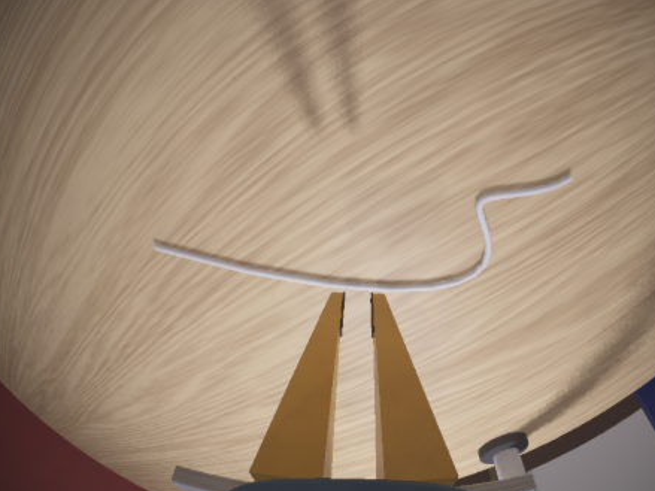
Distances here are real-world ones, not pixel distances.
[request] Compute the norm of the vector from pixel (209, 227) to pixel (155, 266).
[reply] Approx. 7.5 cm.
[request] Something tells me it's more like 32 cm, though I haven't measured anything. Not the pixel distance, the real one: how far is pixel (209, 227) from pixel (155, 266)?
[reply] Approx. 7.5 cm.
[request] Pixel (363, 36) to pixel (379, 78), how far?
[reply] Approx. 2.9 cm.
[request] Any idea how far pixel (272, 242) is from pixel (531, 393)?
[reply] Approx. 37.9 cm.
